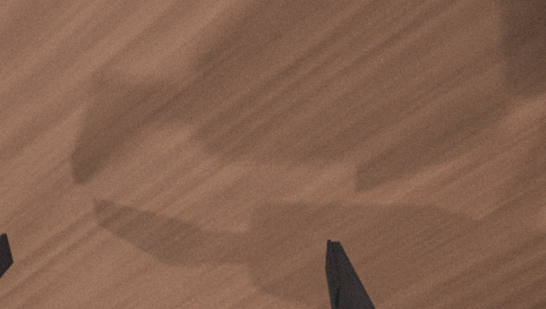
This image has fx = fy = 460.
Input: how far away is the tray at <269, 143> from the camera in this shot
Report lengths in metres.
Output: 0.165 metres
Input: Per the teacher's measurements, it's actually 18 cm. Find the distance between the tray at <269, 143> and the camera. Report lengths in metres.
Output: 0.18 metres
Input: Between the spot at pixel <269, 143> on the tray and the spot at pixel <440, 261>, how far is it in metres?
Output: 0.092 metres
